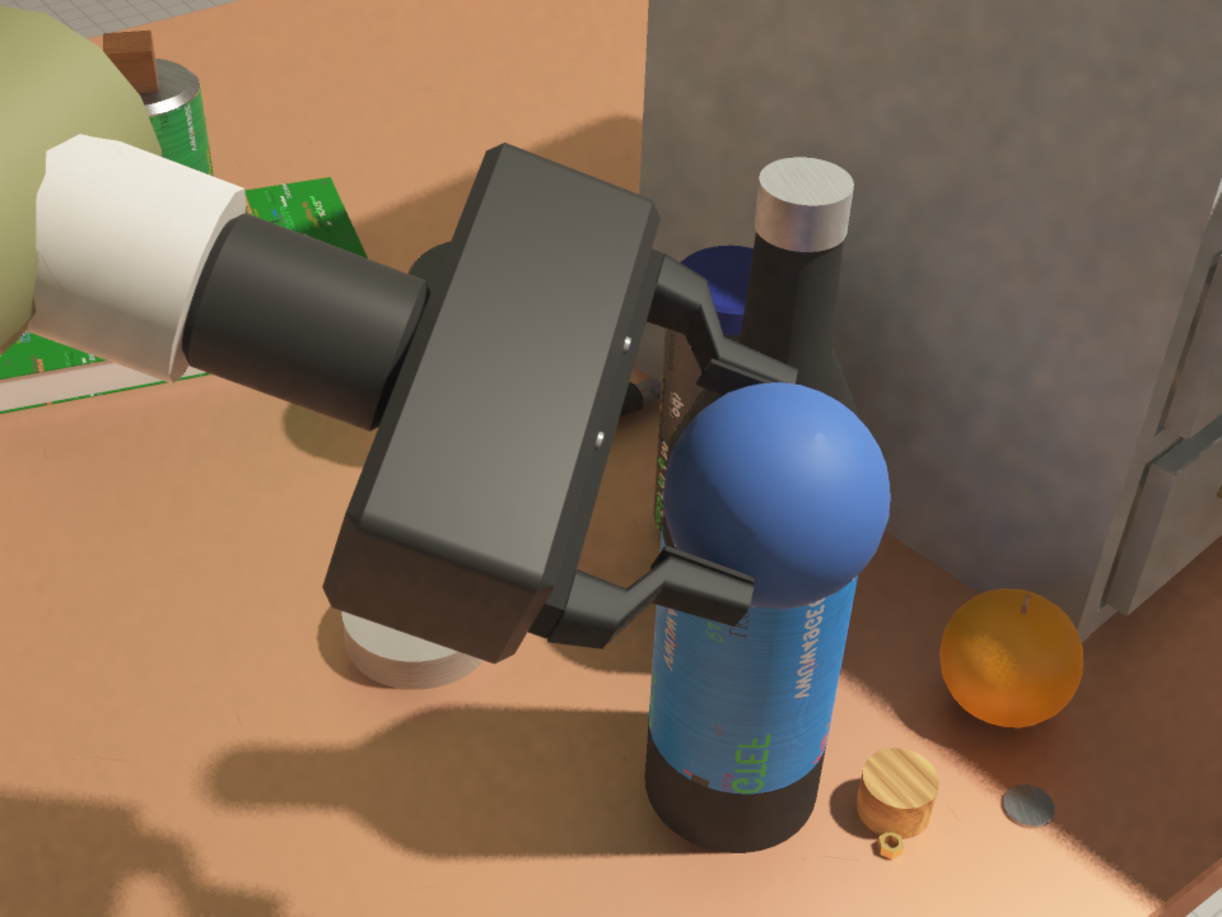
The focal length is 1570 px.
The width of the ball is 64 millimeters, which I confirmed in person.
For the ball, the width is 64 millimeters.
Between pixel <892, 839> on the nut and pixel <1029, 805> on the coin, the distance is 66 millimeters.
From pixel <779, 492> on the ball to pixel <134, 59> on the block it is 562 millimeters.
